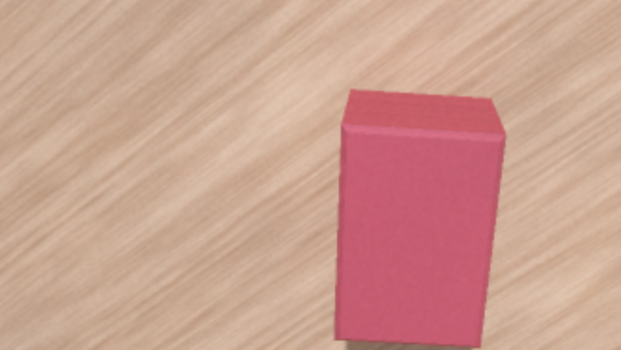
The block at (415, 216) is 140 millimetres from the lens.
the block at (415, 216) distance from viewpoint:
140 millimetres
